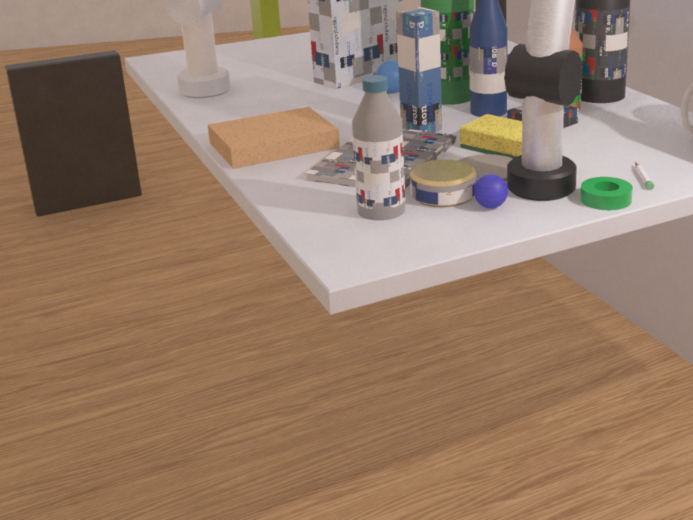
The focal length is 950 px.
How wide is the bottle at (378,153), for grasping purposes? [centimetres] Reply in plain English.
It's about 5.9cm across.
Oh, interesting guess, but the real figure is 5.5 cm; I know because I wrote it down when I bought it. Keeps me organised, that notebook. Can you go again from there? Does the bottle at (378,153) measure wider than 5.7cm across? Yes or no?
No
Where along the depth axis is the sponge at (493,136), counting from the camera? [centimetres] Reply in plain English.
It's 126.5cm away.
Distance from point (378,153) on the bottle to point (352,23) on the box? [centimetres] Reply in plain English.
I get 55.7cm.
